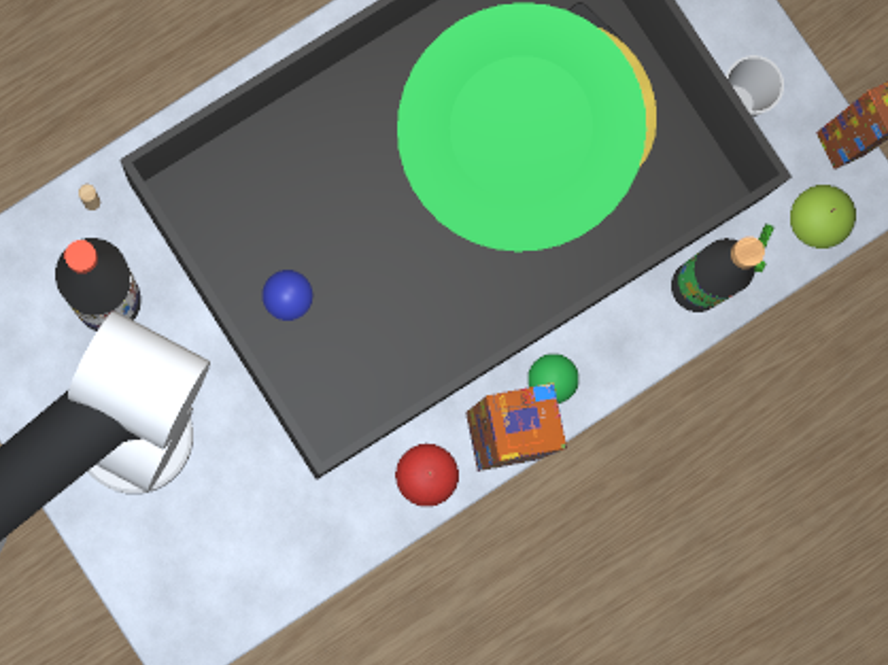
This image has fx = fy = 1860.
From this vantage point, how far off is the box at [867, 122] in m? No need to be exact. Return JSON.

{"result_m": 2}

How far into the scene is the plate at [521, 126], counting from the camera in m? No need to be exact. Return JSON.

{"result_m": 2}

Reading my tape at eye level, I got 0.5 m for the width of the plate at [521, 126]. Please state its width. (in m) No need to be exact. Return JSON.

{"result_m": 0.5}

